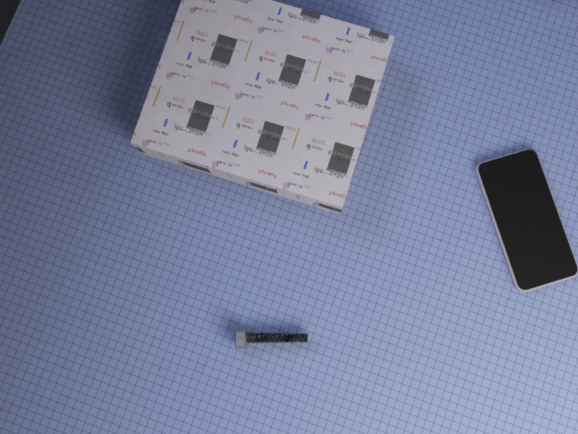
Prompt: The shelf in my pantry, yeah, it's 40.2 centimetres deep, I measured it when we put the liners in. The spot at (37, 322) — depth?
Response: 62.9 centimetres.

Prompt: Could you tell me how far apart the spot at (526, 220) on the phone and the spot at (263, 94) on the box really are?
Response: 30.7 centimetres.

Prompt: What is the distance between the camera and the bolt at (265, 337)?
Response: 60.1 centimetres.

